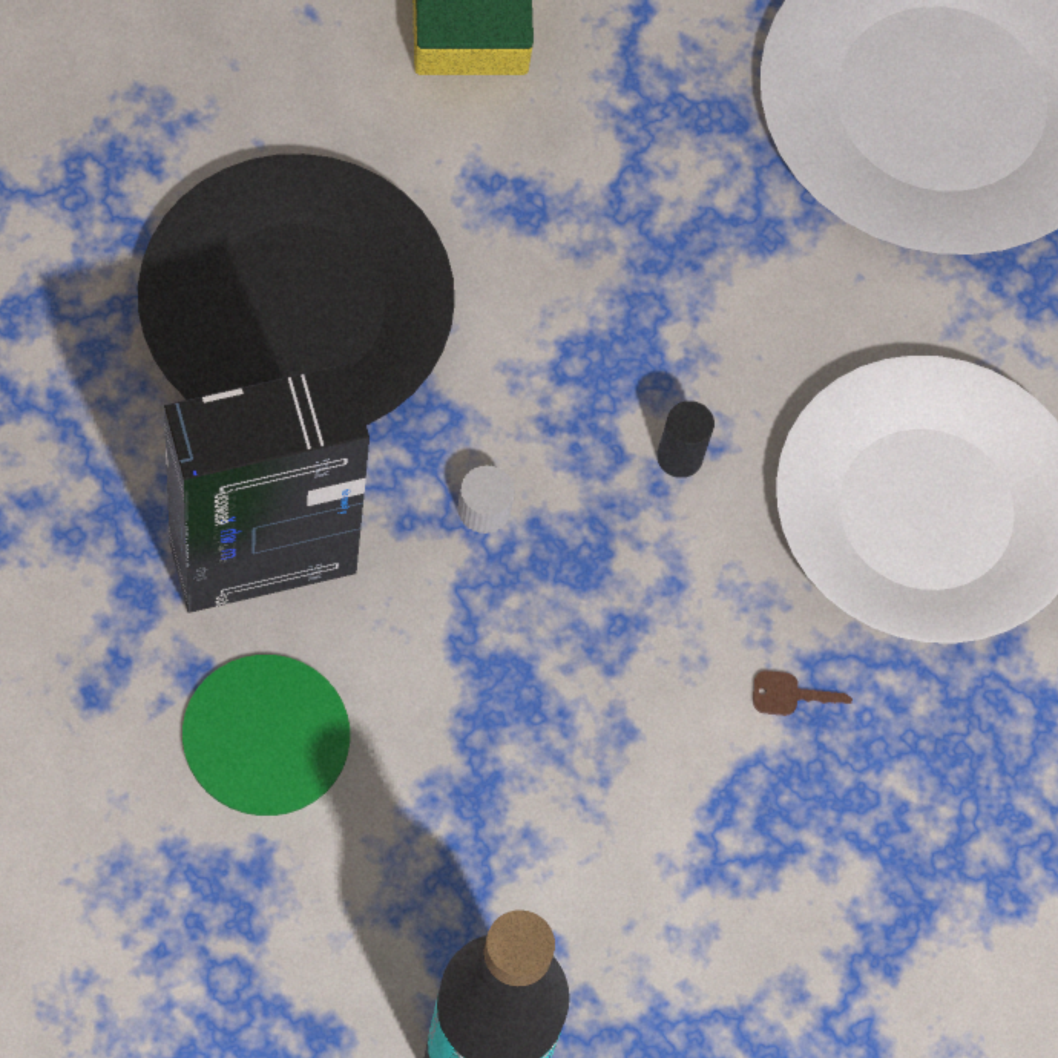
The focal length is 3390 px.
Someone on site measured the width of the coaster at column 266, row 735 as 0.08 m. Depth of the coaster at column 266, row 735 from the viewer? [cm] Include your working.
Real size = 8.0 cm, as given
Opposite edges: (183, 735), (348, 735)
Size in the image = 348 - 183 = 165 px
Depth = focal length × real size / size in the image = 3390 × 8.0 / 165 = 164.4 cm
